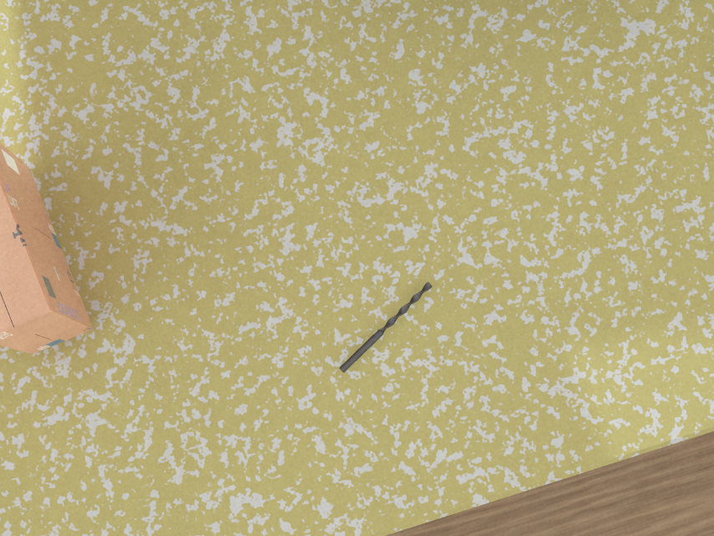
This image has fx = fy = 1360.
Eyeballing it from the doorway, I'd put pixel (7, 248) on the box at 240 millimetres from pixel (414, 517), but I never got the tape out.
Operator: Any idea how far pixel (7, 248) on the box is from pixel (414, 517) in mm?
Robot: 206 millimetres
